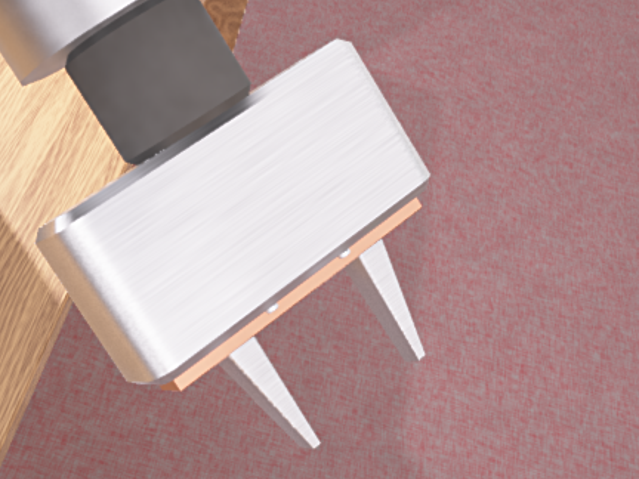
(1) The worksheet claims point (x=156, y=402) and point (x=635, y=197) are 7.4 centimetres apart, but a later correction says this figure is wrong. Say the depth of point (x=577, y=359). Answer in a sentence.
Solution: The camera is separated from point (x=577, y=359) by 182 centimetres.
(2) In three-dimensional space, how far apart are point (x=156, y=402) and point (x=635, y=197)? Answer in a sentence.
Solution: The straight-line distance between point (x=156, y=402) and point (x=635, y=197) is 111.2 centimetres.
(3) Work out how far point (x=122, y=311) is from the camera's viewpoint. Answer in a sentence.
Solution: The depth of point (x=122, y=311) is 34.9 centimetres.
